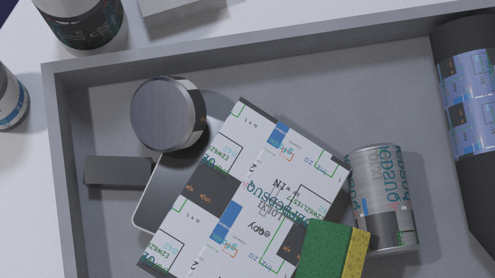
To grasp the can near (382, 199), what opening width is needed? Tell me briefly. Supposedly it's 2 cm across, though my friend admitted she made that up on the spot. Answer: It's about 6.5 cm across.
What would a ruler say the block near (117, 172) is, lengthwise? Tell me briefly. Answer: around 7.8 cm
